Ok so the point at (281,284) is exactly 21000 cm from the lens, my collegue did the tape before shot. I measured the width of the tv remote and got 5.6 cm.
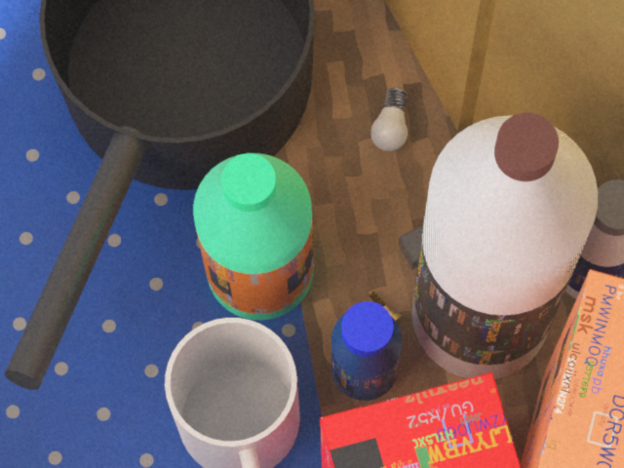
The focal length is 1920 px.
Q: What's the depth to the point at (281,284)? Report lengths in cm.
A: 21000 cm can't be right. It looks like about 115.6 cm.
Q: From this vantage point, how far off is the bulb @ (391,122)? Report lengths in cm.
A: Approximately 123.6 cm
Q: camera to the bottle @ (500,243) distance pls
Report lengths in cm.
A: Approximately 97.2 cm
